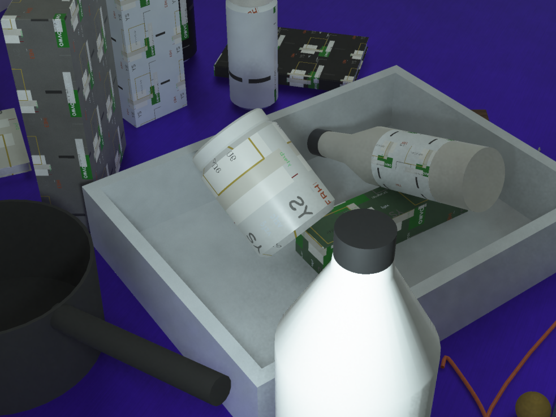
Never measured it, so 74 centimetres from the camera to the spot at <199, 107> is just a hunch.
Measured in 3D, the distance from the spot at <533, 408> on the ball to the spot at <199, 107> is 57.2 centimetres.
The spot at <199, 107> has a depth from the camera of 107.3 centimetres.
